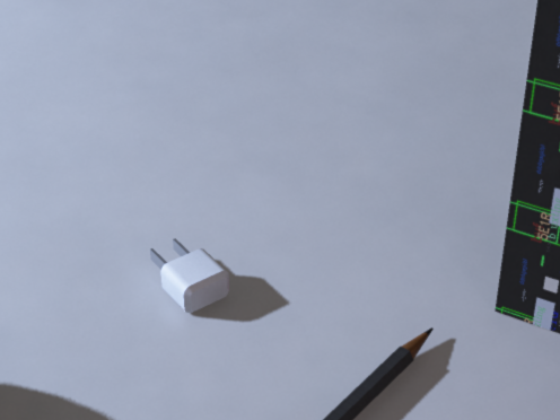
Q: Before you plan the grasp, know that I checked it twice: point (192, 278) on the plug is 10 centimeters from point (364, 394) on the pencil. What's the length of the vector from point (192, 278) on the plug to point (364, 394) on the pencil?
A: 10 centimeters.
